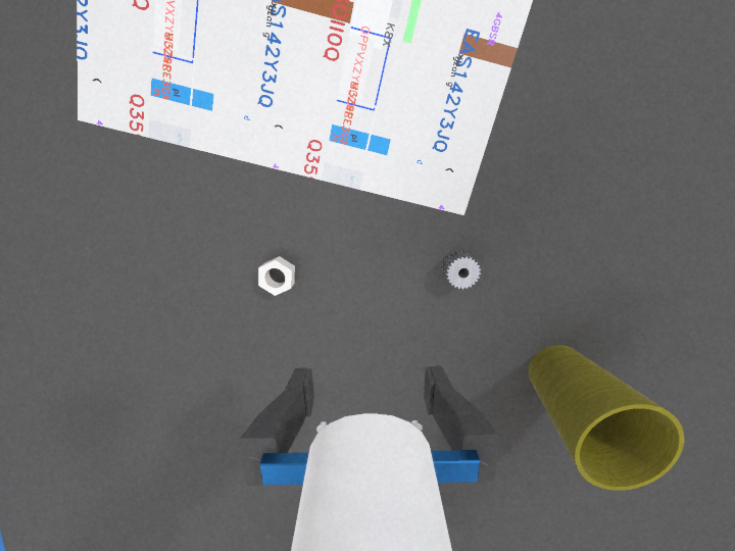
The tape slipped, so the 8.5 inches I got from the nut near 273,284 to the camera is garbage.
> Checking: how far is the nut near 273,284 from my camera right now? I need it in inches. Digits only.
11.2
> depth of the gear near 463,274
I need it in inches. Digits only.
10.8
